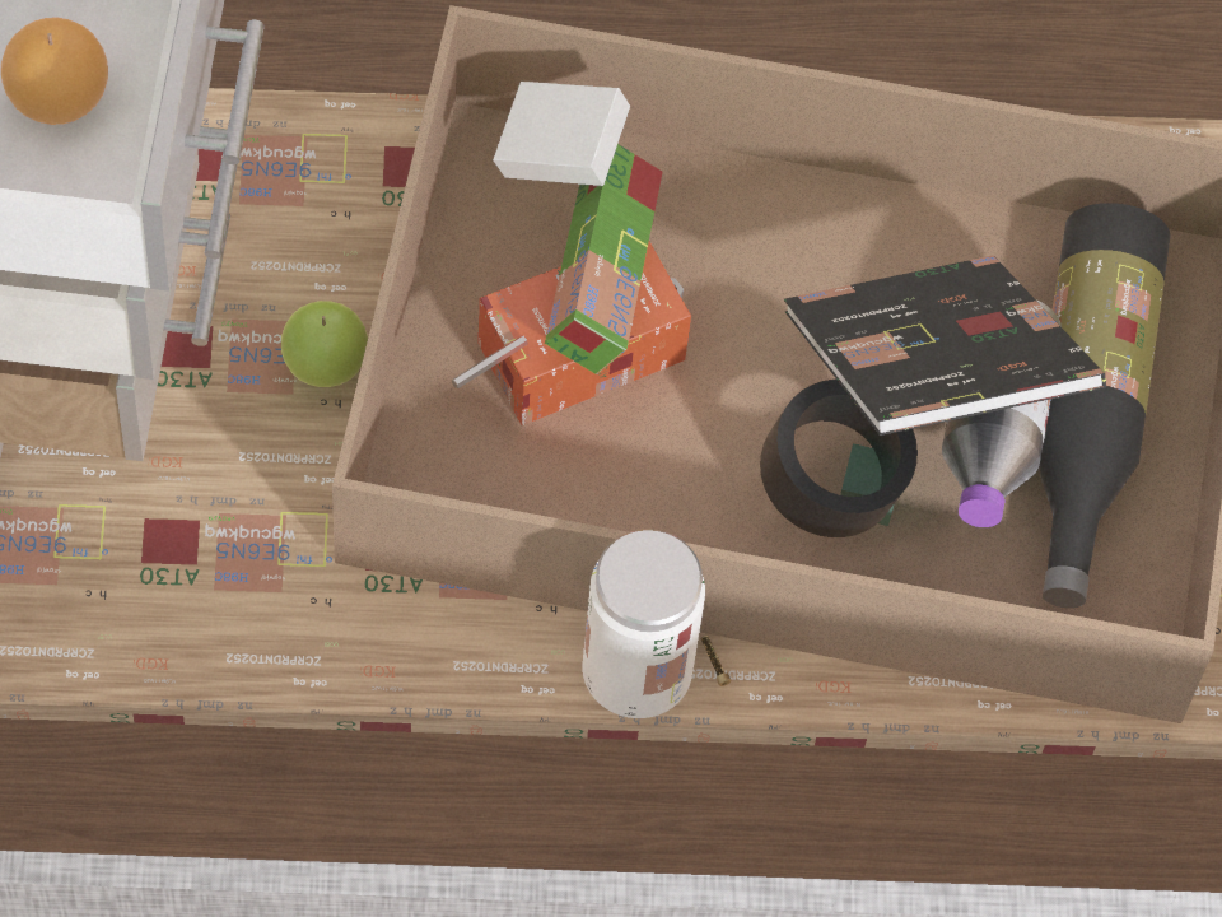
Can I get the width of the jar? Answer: I'd put it at 0.07 m.
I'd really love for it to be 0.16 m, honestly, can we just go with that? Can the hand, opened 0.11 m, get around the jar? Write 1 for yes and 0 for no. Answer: 1
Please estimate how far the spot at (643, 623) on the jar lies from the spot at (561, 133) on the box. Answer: Roughly 0.4 m in a straight line.
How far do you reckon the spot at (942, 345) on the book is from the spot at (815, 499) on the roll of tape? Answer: ~0.14 m
